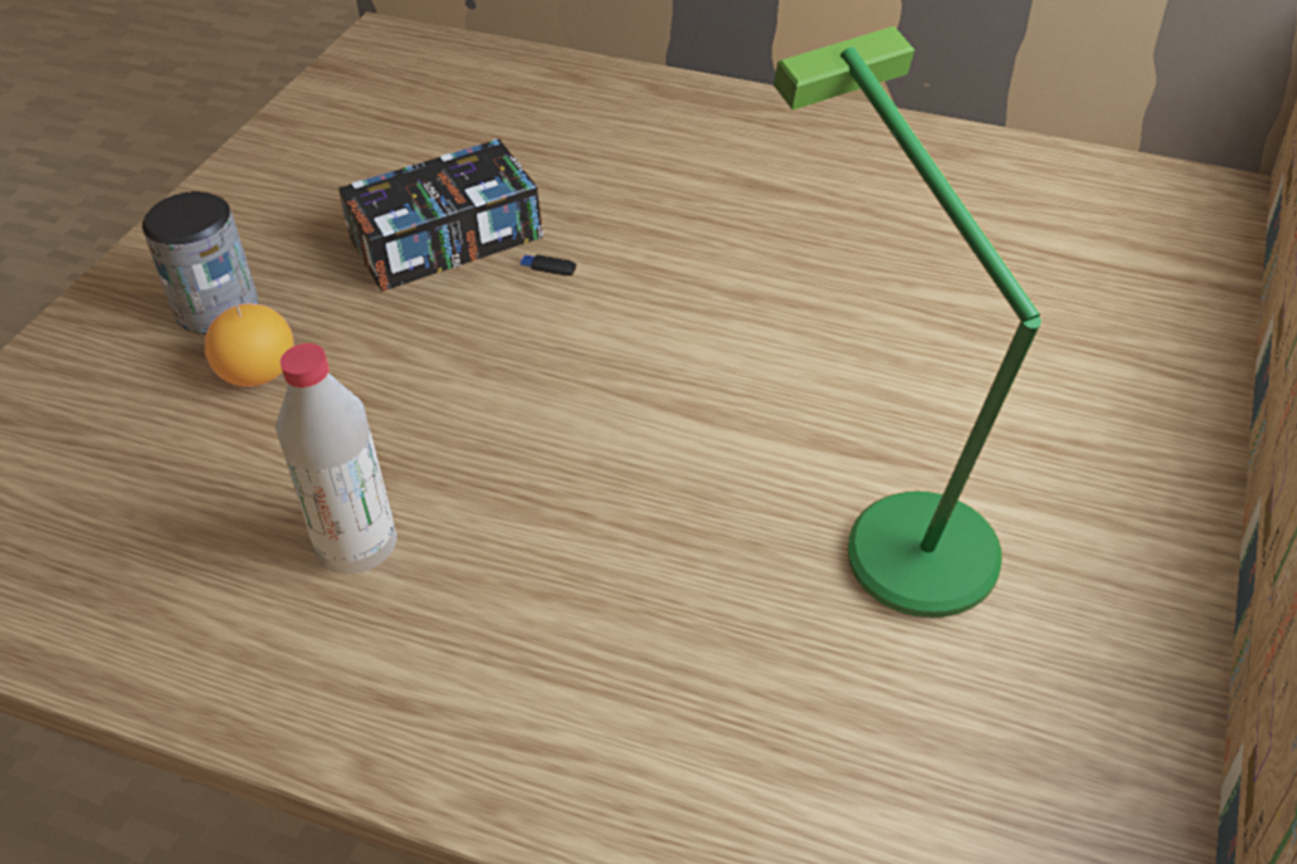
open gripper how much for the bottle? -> 0.06 m
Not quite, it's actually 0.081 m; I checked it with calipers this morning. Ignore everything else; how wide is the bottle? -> 0.081 m
